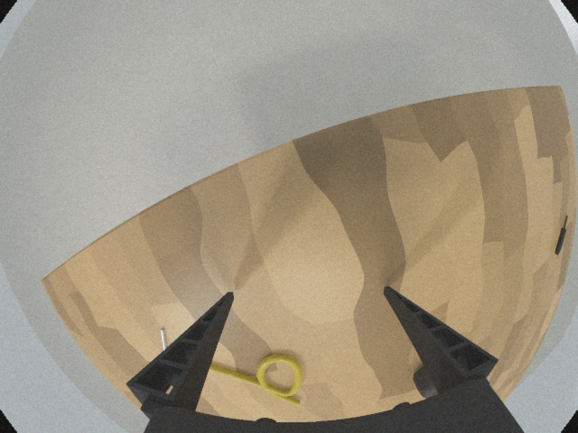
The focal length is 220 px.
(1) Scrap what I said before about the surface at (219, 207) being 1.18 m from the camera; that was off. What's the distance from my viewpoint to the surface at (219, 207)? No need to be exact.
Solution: about 0.12 m
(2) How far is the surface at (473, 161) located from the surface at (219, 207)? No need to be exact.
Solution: about 0.17 m
